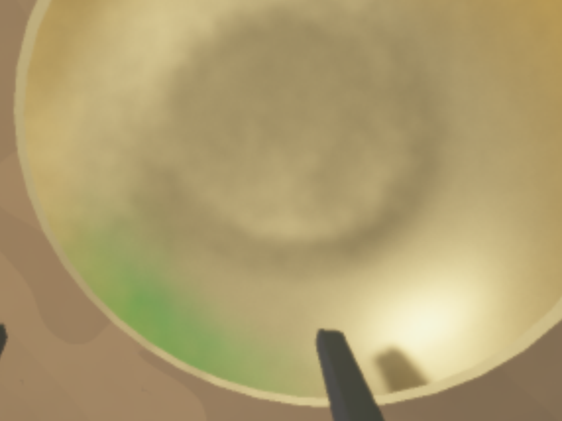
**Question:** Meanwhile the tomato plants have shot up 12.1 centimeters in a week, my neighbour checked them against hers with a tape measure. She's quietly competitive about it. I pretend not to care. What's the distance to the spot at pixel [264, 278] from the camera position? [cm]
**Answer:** 15.2

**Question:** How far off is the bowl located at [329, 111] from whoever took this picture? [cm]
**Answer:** 12.8

